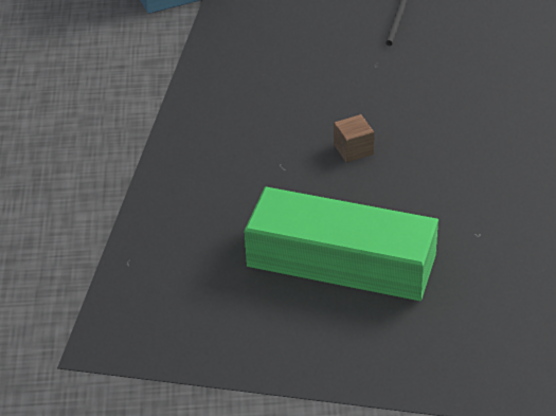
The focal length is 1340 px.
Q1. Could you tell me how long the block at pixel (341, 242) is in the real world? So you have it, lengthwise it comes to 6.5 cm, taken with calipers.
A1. 6.5 cm

